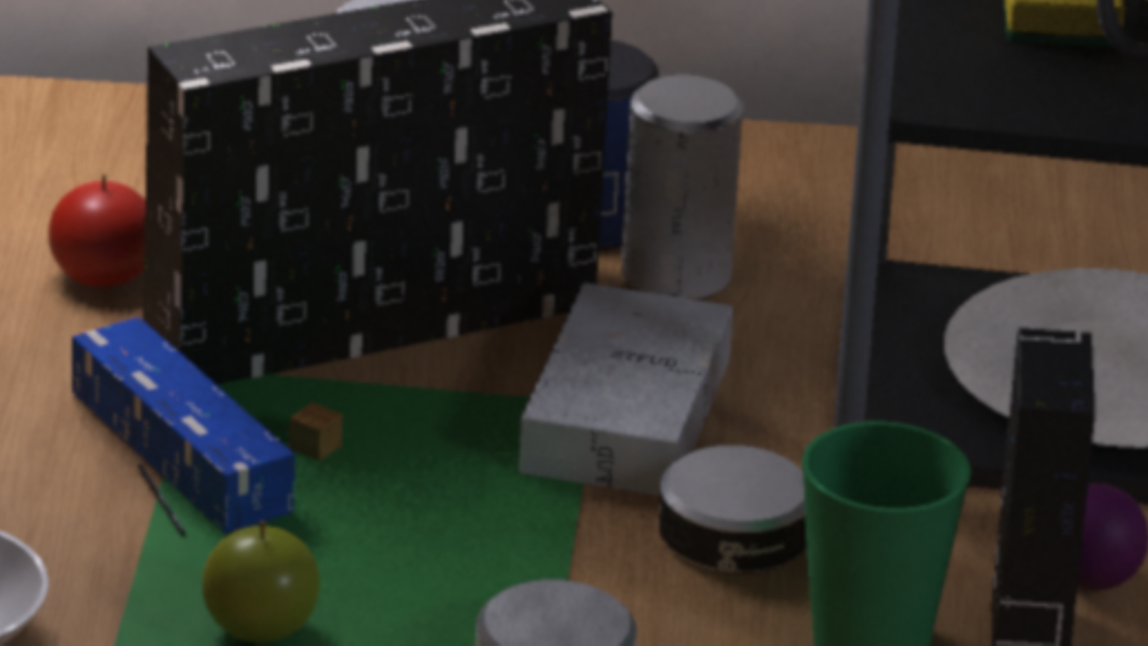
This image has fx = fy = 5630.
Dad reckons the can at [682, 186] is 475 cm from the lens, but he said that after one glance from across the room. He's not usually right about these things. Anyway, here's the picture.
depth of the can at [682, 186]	330 cm
